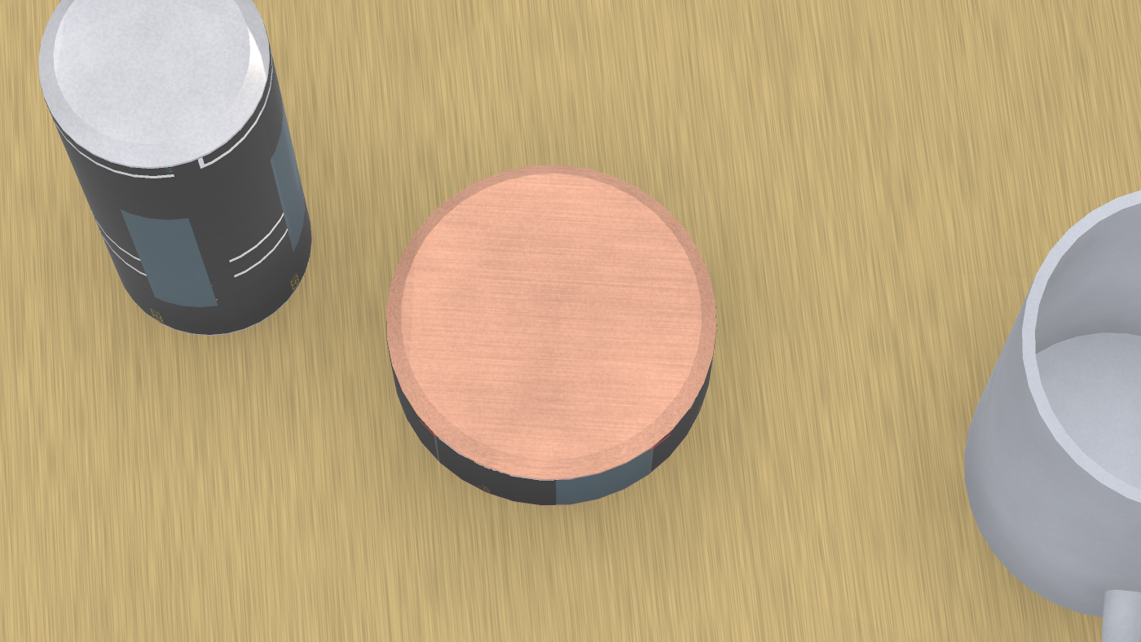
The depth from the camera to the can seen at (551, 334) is 31 inches.
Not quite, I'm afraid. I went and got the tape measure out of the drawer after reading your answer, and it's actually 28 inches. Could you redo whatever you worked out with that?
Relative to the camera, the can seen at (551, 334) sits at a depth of 28 inches.
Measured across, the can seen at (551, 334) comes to 3 inches.
